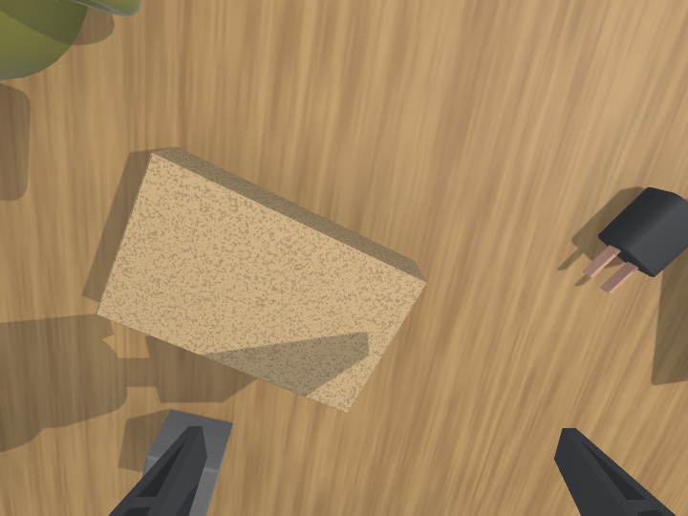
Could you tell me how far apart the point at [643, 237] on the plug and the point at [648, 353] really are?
7.9 cm
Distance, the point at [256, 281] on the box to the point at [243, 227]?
2.2 cm
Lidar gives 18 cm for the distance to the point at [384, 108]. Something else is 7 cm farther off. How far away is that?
25 cm
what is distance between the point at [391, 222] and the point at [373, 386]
9.2 cm
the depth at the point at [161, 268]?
17 cm
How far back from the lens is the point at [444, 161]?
18.8 cm
